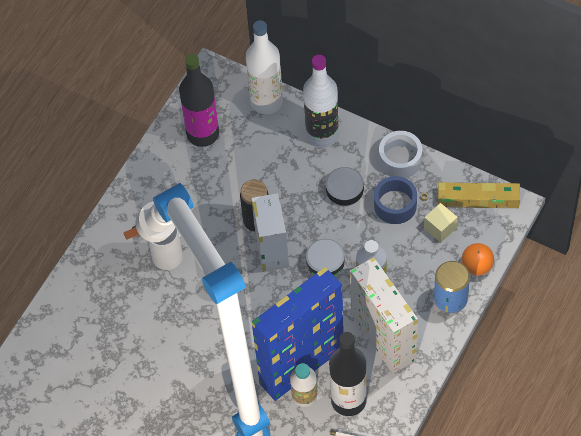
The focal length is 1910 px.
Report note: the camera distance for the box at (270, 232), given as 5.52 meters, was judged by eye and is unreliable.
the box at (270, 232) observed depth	4.08 meters.
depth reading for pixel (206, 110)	4.25 meters.
